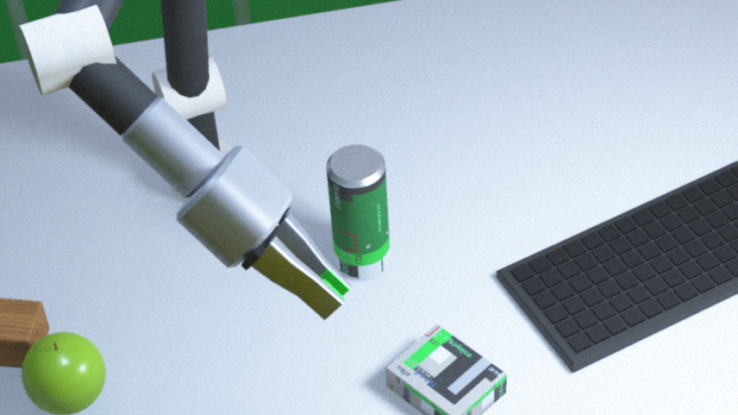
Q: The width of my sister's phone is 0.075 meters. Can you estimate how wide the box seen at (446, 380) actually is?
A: Looks like 0.09 meters.
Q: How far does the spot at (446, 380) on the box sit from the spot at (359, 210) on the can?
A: It comes to 0.17 meters.
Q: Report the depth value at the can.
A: Somewhere near 1.6 meters.
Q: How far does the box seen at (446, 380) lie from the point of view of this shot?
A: Roughly 1.55 meters.
